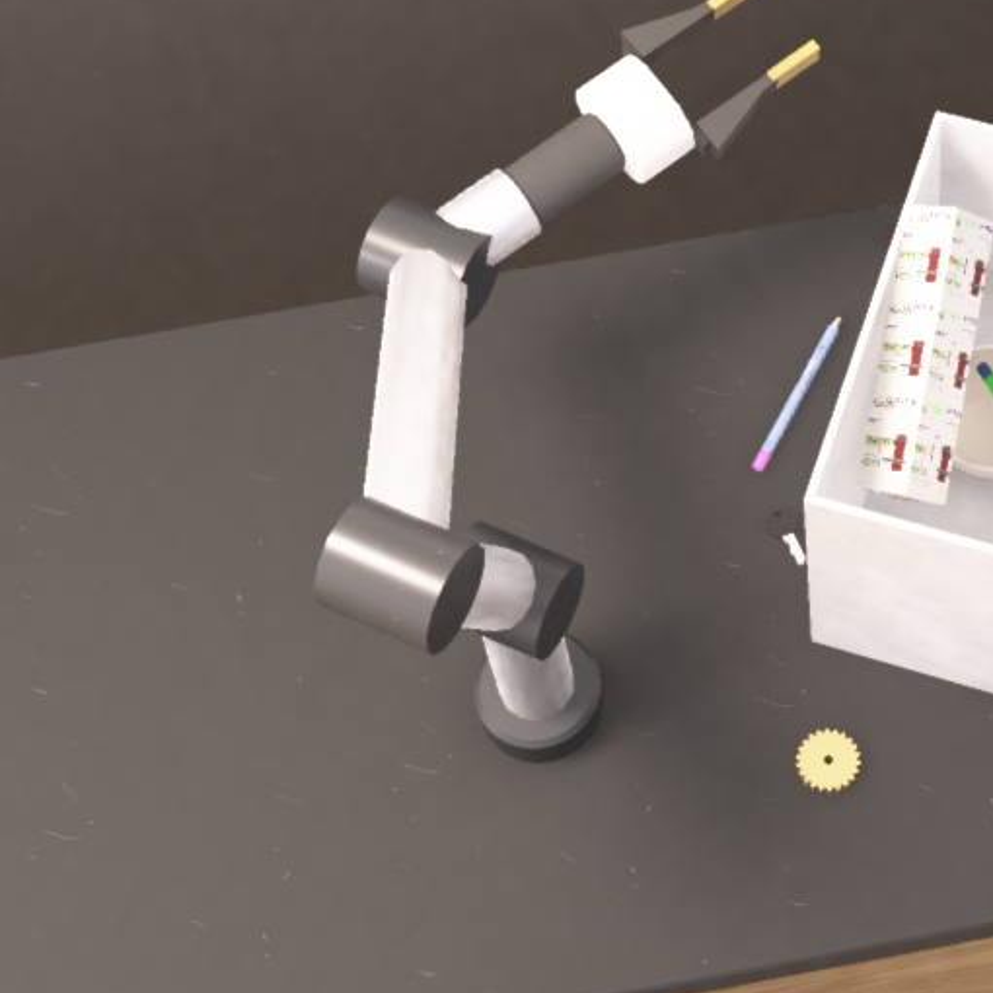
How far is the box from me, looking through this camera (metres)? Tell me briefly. The camera is separated from the box by 1.74 meters.
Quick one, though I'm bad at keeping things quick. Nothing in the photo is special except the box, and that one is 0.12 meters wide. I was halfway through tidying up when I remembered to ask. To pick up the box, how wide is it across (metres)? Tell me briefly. The box measures 0.12 meters across.
